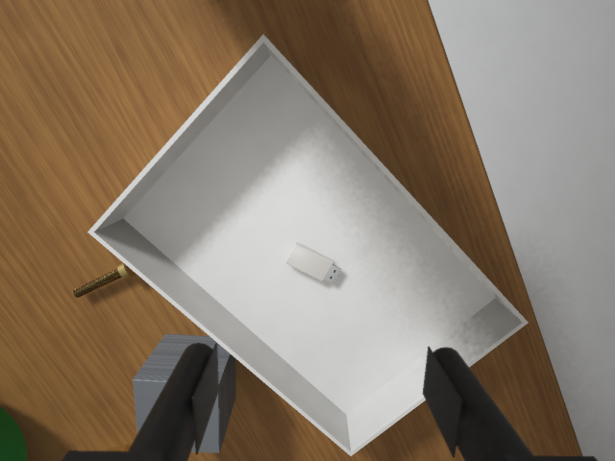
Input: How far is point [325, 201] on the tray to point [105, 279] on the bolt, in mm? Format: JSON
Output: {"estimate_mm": 192}
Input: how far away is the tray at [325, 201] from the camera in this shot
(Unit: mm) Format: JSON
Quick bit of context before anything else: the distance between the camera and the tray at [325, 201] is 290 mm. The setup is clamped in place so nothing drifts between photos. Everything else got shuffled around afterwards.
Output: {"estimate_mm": 290}
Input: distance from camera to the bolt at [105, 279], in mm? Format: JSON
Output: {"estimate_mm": 302}
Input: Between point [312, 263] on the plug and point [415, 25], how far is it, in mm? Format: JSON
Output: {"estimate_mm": 190}
